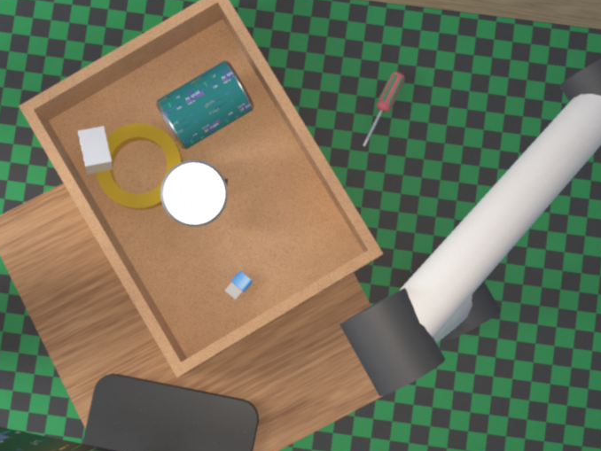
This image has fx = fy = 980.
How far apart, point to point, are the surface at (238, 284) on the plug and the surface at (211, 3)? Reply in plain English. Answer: In the real scene, the surface at (238, 284) on the plug and the surface at (211, 3) are separated by 36.6 cm, point to point.
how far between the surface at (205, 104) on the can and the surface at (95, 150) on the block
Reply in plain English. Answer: Going straight from the surface at (205, 104) on the can to the surface at (95, 150) on the block covers 15.1 cm.
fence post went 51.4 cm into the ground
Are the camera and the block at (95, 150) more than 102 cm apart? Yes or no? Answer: Yes.
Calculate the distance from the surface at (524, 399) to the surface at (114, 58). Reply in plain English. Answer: Going straight from the surface at (524, 399) to the surface at (114, 58) covers 69.2 cm.
